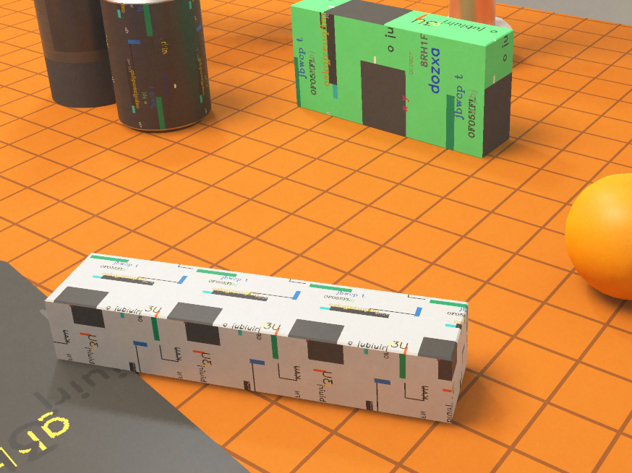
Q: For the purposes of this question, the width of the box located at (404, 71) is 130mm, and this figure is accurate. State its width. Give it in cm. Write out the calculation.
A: Physical size = 13.0 cm (your figure)
No estimate is needed, so the answer is 13.0 cm.
